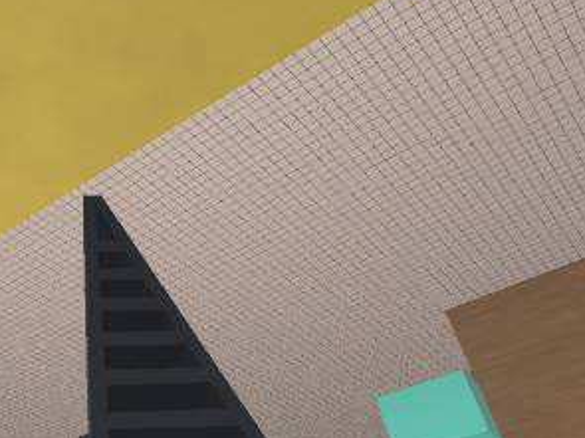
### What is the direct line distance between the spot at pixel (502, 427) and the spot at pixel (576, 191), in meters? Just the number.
0.67

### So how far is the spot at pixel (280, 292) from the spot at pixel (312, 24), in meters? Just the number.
1.638

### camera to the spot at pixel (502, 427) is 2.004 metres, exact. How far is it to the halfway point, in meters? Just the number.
1.002

